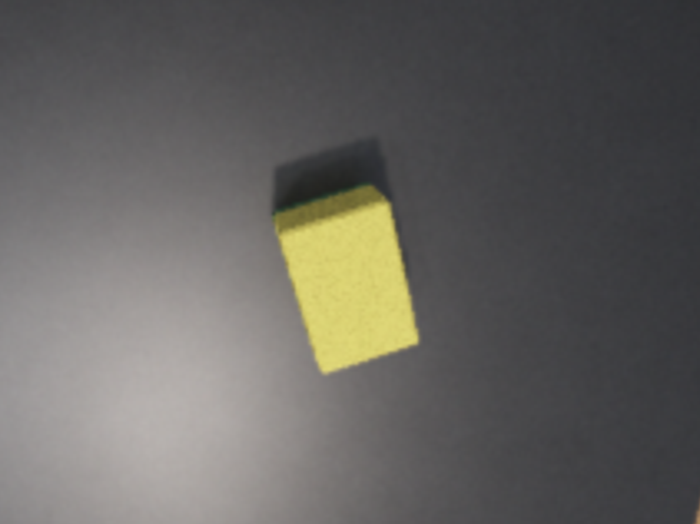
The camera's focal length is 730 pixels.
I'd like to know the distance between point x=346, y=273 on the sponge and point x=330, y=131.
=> 81mm
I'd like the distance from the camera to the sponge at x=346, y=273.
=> 403mm
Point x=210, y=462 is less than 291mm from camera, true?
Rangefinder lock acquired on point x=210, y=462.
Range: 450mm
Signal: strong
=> no
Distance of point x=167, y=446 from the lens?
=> 437mm
